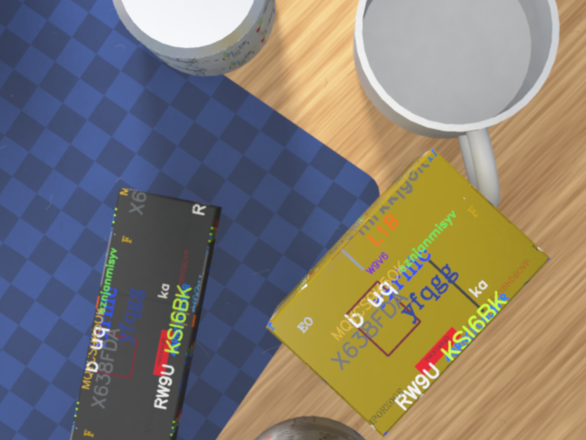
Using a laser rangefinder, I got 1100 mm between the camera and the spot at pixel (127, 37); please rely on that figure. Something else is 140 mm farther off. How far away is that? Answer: That would be 1240 mm.
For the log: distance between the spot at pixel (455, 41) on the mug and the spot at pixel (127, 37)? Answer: I get 190 mm.
